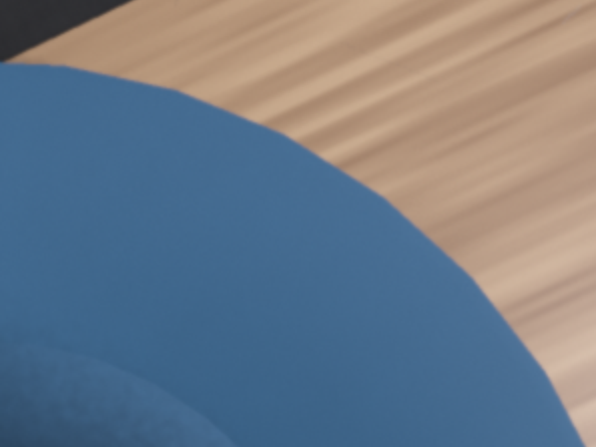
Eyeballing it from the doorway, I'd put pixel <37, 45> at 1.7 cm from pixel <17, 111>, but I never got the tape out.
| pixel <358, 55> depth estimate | 22.2 cm |
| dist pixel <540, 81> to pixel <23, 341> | 10.4 cm |
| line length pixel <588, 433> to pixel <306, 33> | 8.8 cm |
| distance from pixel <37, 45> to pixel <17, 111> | 2.3 cm |
